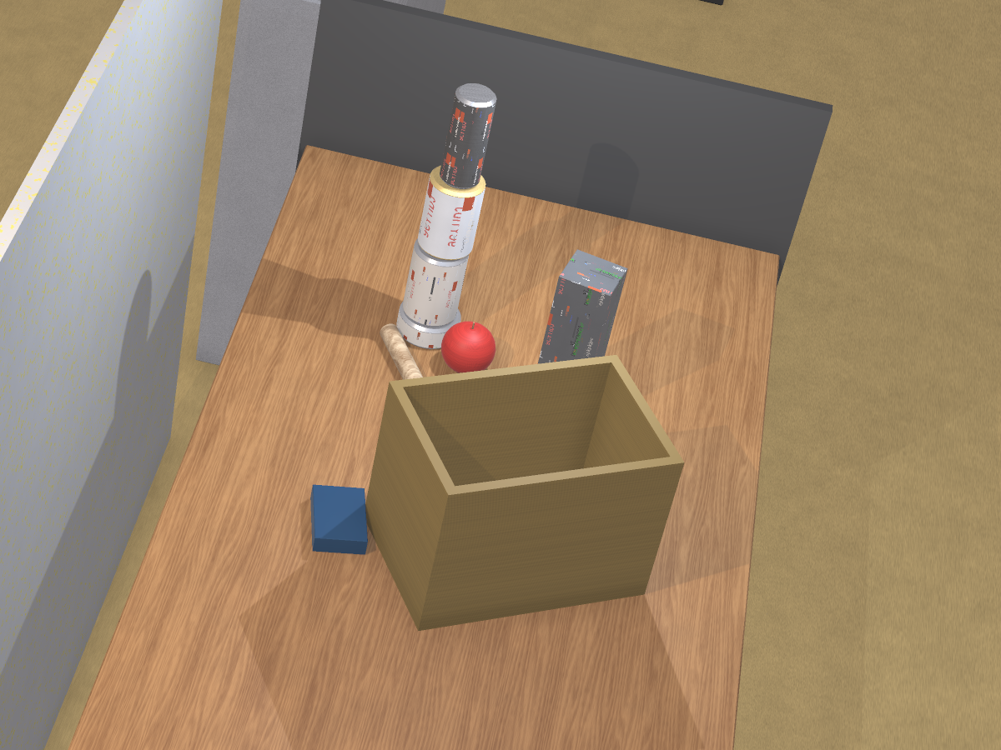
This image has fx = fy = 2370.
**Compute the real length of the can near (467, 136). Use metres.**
0.14 m.

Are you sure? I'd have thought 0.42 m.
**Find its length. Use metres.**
0.14 m.

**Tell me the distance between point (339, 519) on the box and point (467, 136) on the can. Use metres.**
0.52 m.

